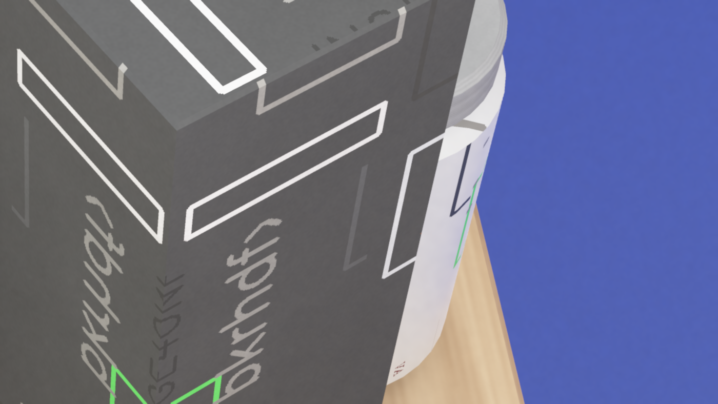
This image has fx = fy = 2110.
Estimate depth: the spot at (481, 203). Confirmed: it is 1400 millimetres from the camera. 1400 millimetres
